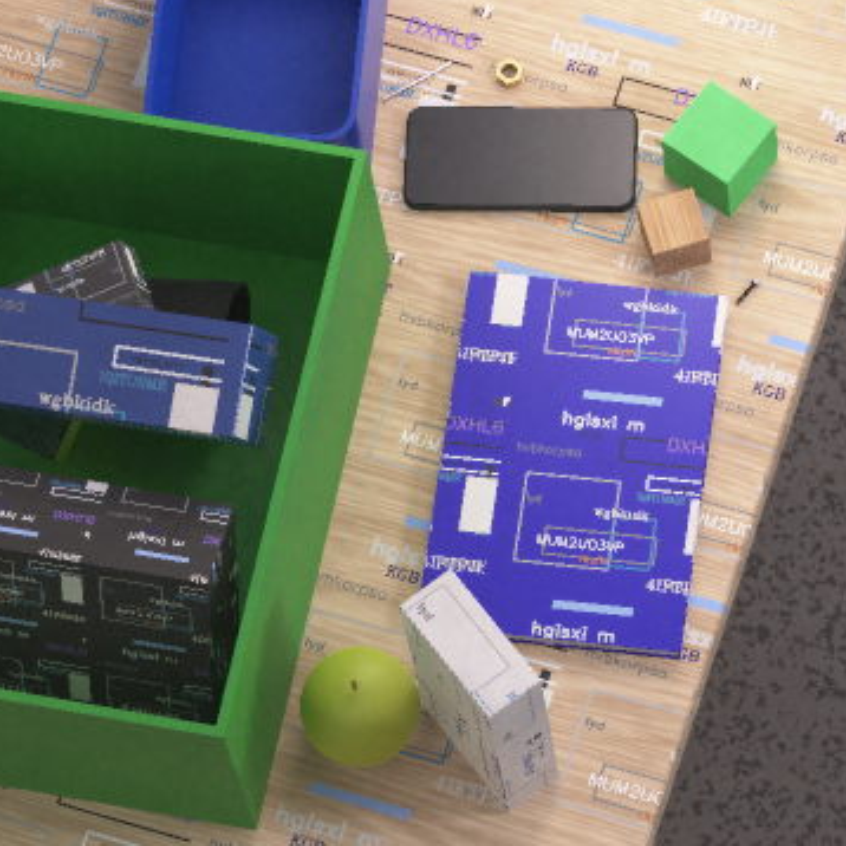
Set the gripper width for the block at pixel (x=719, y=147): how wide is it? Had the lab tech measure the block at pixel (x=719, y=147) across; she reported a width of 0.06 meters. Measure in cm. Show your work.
Physical size ≈ 6.0 cm (your figure)
No estimate is needed, so the answer is 6.0 cm.
